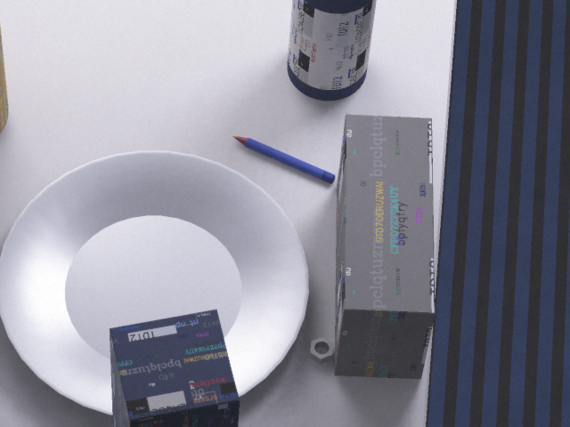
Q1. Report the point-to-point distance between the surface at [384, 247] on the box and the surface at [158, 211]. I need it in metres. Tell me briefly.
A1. Roughly 0.2 m in a straight line.

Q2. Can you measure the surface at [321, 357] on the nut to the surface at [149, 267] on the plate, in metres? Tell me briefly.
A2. I'd say 0.15 m.

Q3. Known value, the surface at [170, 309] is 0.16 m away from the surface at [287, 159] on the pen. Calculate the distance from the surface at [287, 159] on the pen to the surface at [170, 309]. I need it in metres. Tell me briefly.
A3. Straight line: 0.16 m.

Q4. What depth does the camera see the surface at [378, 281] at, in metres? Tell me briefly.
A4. 1.59 m from the camera.

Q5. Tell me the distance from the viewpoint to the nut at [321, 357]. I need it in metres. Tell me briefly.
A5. That's 1.66 m.

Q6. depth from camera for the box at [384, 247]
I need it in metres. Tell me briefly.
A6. The depth is 1.61 m.

